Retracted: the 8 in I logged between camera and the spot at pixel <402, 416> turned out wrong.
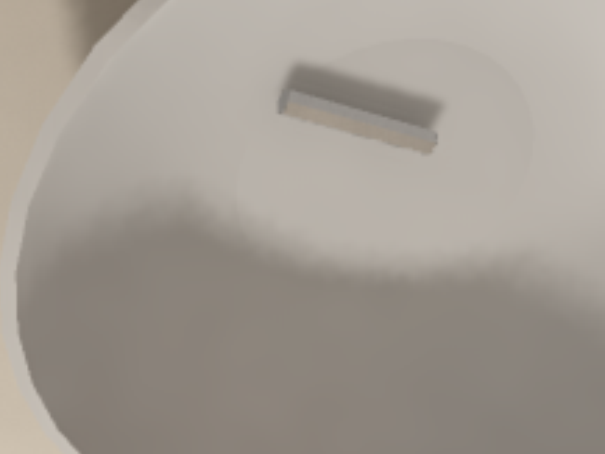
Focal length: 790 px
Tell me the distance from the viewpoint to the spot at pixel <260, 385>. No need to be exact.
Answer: 8 in.
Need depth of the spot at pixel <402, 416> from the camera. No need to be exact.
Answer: 9 in.
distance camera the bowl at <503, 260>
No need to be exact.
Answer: 9 in.
